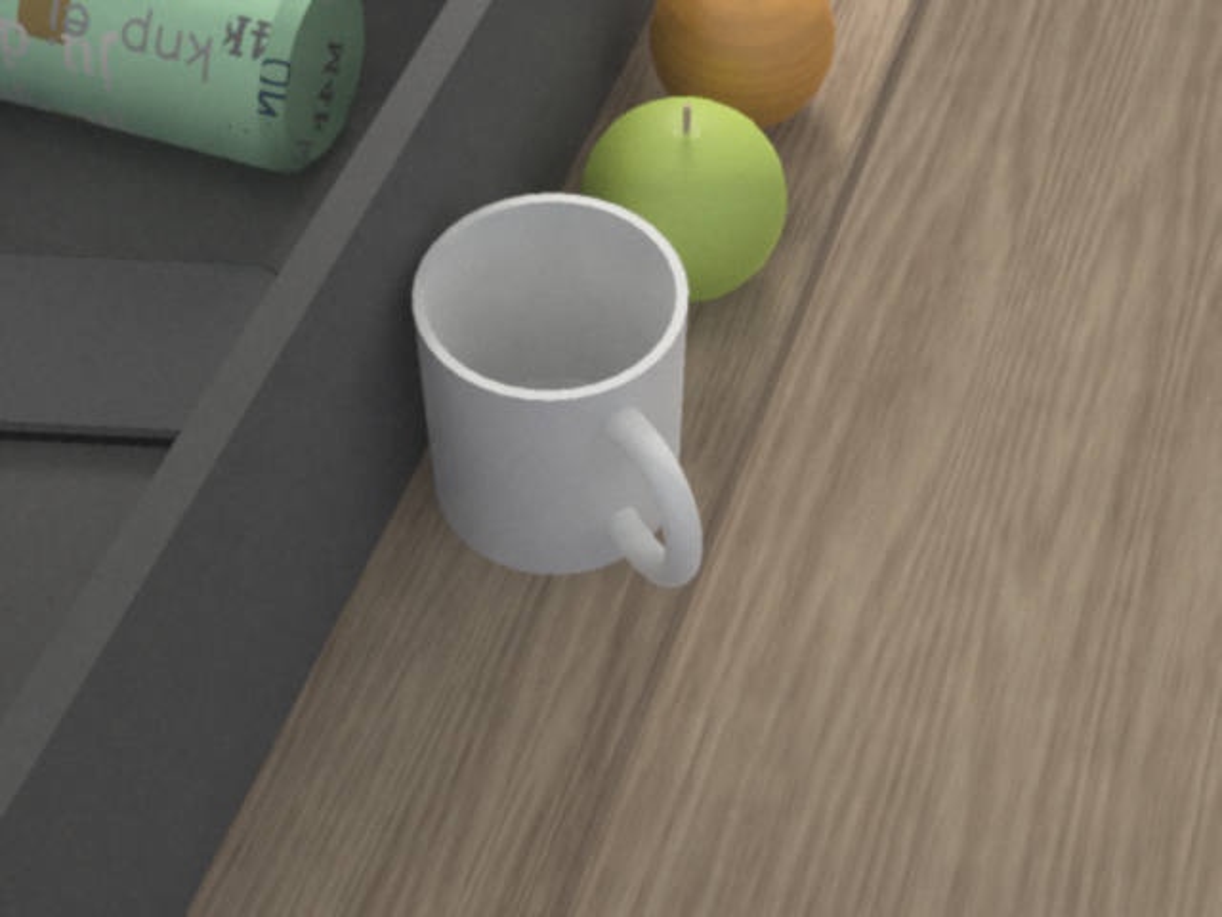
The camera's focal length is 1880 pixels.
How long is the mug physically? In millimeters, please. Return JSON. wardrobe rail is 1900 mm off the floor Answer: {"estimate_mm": 108}
